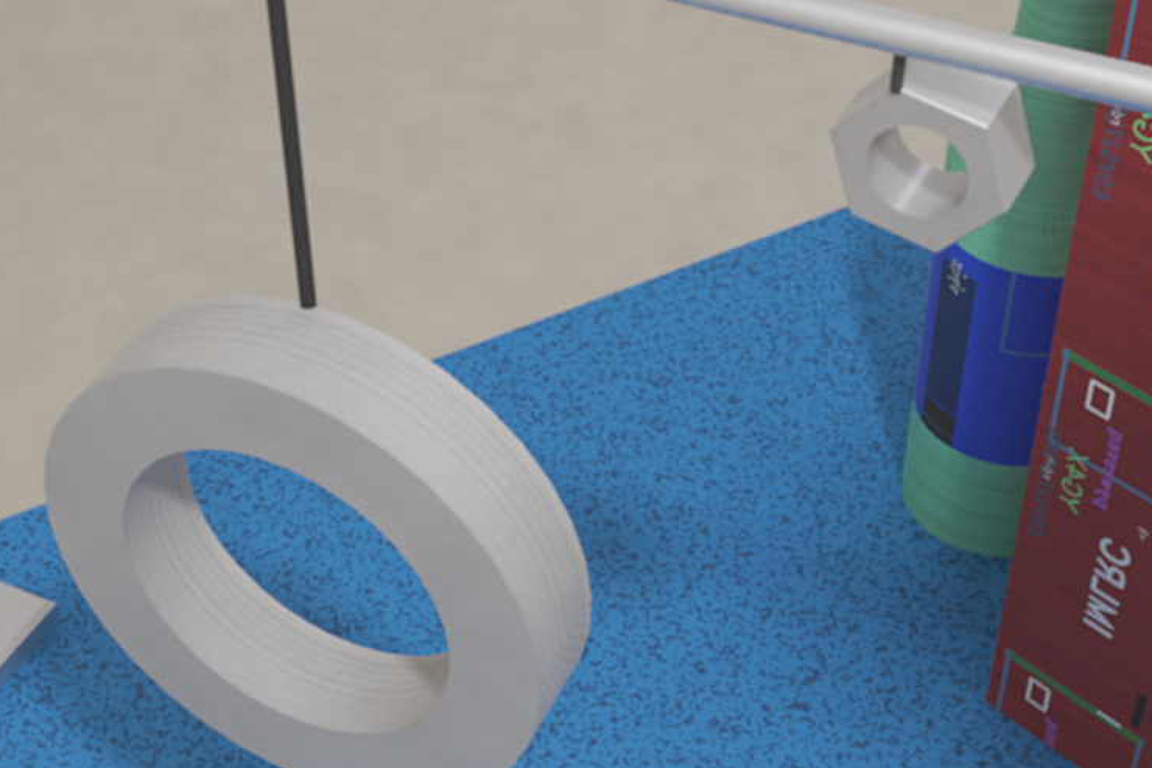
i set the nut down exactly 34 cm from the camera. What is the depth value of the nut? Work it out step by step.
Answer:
Distance = 34.0 cm, as given
No estimate is needed, so the answer is 34.0 cm.
